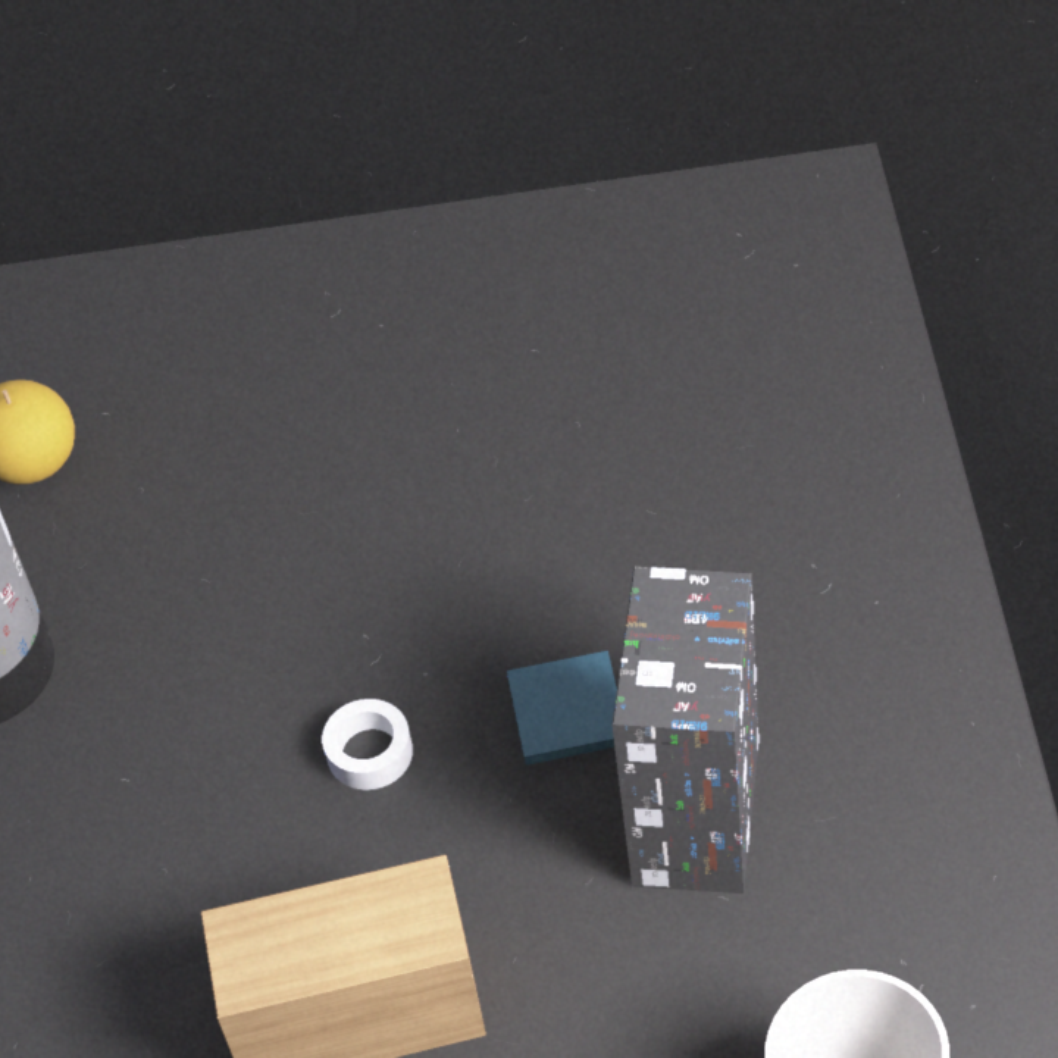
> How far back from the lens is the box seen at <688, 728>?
~1.43 m
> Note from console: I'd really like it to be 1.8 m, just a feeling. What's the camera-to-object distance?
~1.43 m
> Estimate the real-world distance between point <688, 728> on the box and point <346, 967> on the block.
~0.21 m
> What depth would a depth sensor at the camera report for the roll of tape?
~1.62 m
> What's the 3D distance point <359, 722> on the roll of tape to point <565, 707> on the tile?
~0.12 m
